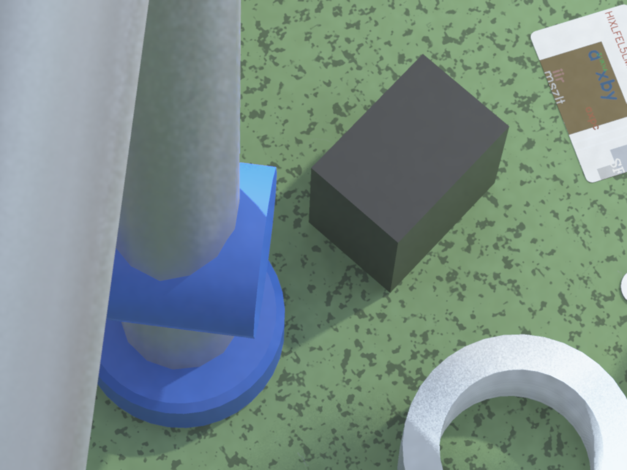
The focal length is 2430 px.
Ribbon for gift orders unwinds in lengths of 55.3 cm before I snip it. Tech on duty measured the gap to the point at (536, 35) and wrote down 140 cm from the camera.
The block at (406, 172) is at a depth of 127.9 cm.
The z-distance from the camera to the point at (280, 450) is 132 cm.
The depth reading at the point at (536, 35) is 140 cm.
